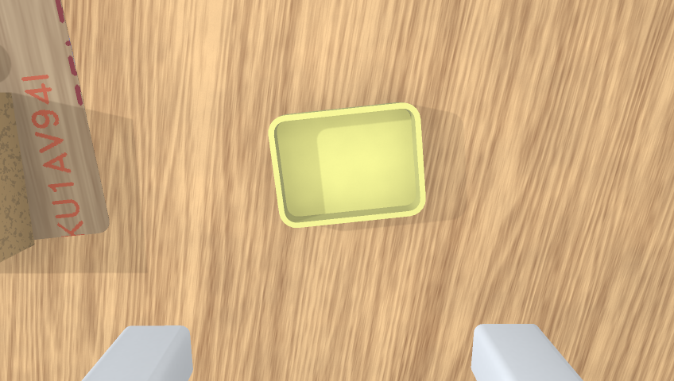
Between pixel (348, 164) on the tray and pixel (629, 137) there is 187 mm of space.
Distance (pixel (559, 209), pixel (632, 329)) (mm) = 110
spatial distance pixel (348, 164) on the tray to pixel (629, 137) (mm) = 187
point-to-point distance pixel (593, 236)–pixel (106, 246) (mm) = 338
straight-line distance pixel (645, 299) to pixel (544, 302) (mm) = 73
